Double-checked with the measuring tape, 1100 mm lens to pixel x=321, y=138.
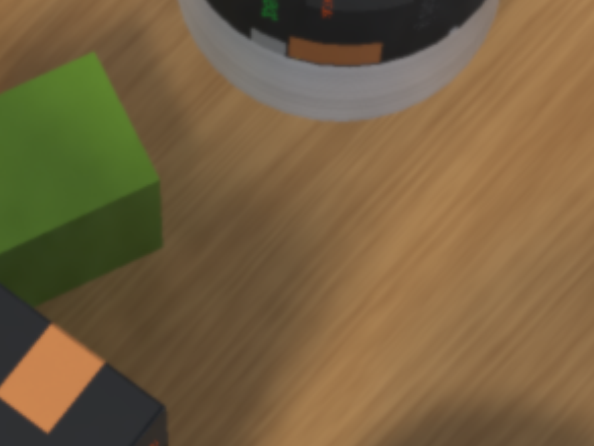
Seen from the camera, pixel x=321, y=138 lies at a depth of 1100 mm.
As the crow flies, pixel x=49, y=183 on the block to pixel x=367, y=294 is 129 mm.
